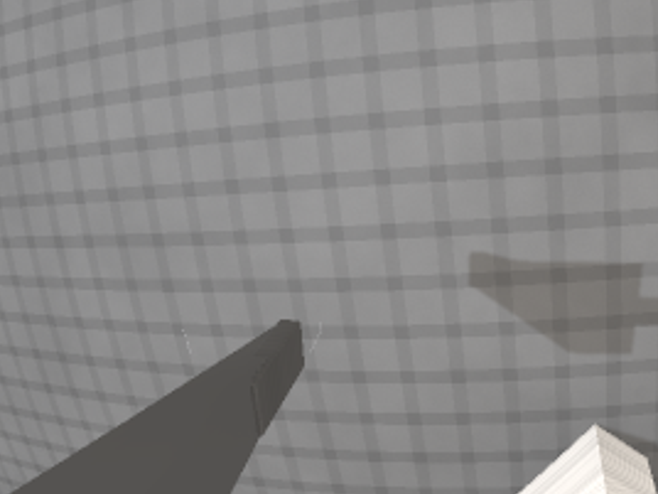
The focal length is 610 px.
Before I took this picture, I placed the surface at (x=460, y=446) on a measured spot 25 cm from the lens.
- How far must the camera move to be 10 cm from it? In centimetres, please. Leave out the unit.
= 15
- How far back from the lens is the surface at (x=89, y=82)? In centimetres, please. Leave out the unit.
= 25.3
